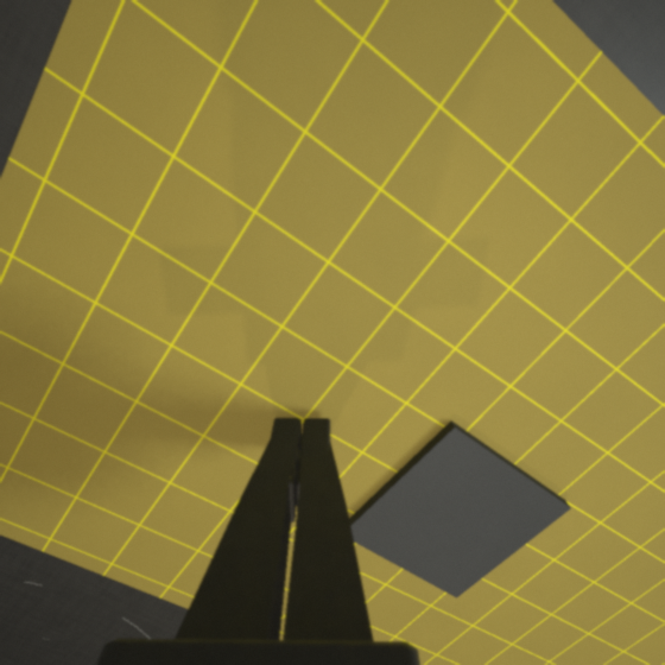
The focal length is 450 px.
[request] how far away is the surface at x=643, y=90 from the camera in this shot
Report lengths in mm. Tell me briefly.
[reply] The camera is 115 mm from the surface at x=643, y=90.
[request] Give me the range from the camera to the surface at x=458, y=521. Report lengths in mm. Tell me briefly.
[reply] It's about 167 mm away.
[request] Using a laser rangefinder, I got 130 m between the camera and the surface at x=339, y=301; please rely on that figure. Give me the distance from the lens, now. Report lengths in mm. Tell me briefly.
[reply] 130 m can't be right. It looks like about 134 mm.
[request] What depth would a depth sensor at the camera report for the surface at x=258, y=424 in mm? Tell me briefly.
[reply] About 151 mm from the camera.
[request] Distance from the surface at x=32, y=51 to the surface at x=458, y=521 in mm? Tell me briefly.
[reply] Estimated: 191 mm.
